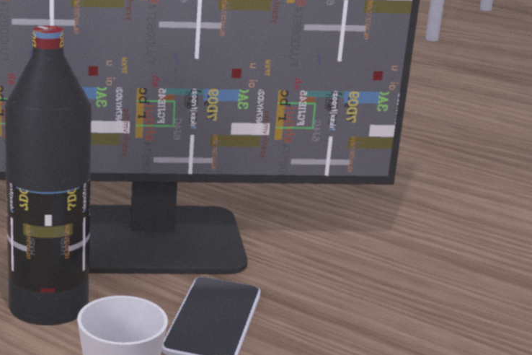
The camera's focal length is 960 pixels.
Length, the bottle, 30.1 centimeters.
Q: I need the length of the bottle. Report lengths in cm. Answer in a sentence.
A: The overall length of the bottle works out to 30.1 centimetres.
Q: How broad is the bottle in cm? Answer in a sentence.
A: The physical width of the bottle comes out to 8.1 centimetres.
